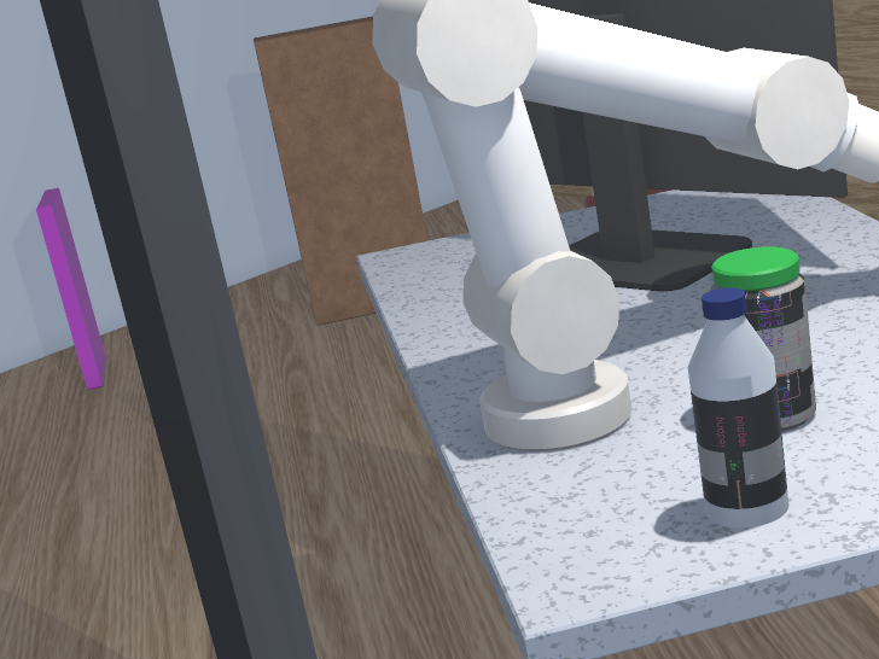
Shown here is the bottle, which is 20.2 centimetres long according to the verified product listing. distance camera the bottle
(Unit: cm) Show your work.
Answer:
True size = 20.2 cm (given)
Endpoints: (723, 288), (748, 526)
Size in the image = √((748 − 723)² + (526 − 288)²) = 239 px
Focal length ≈ 1460 px
Depth = focal length × true size / size in the image = 1460 × 20.2 / 239 = 123.4 cm
